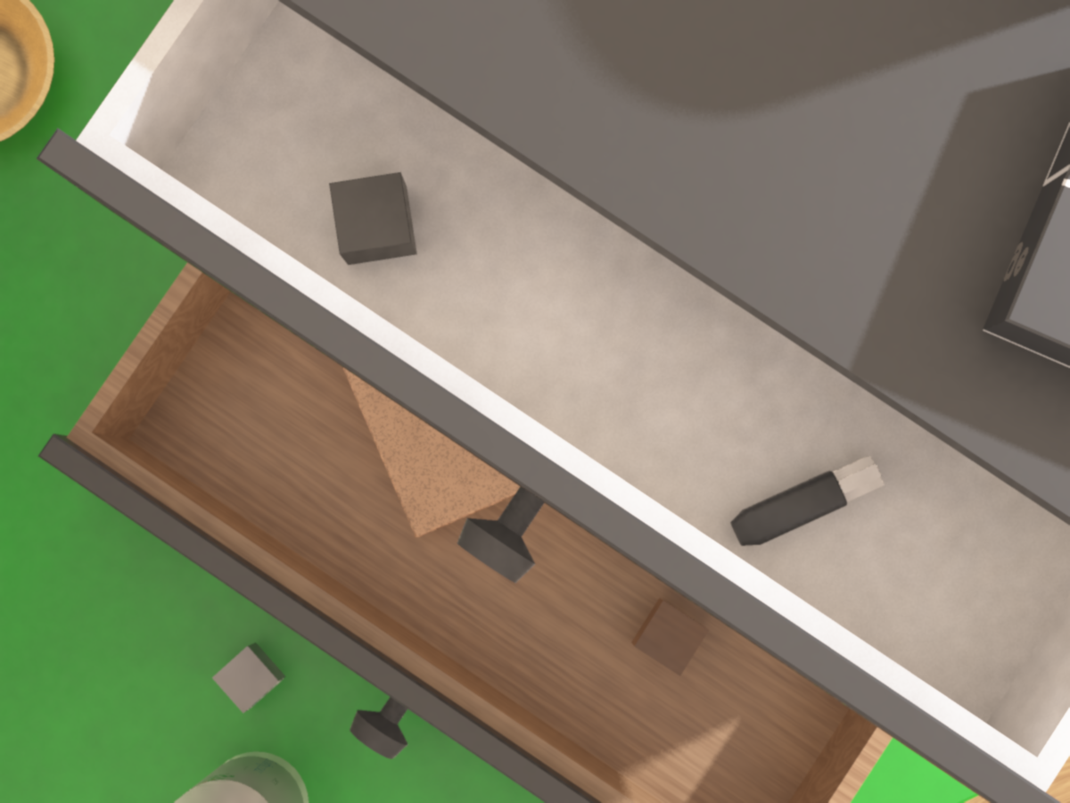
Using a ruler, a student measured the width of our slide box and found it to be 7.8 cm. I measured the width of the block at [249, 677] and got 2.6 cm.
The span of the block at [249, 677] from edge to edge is 2.6 cm.
